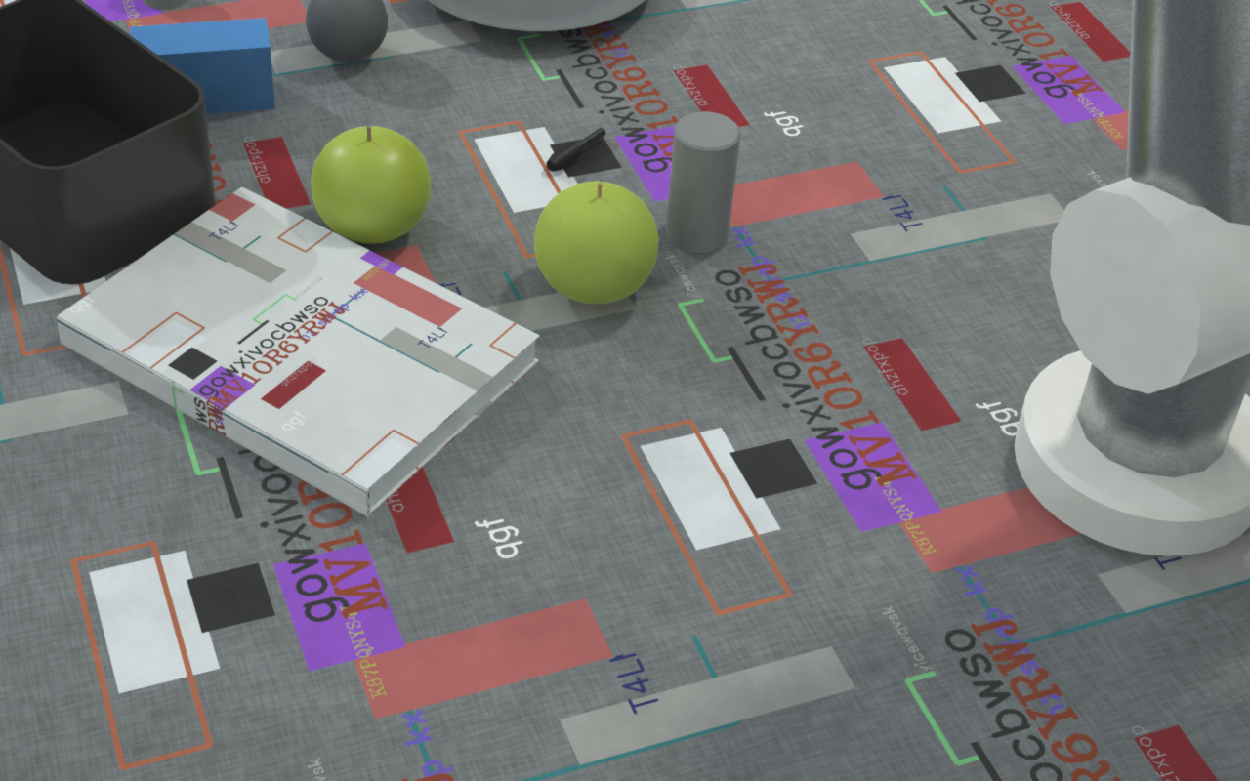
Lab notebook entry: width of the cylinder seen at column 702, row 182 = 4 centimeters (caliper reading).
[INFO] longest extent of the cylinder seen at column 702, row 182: 9 centimeters
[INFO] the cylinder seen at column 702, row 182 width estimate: 4 centimeters
